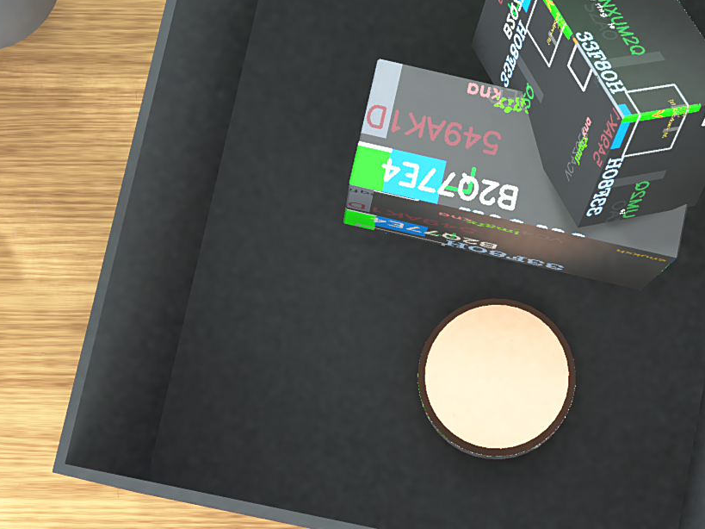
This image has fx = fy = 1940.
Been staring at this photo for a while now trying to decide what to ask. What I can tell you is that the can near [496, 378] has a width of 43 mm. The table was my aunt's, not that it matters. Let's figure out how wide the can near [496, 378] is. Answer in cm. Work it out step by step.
Actual span ≈ 4.3 cm (from the question)
There's nothing to calculate: the width is 4.3 cm.
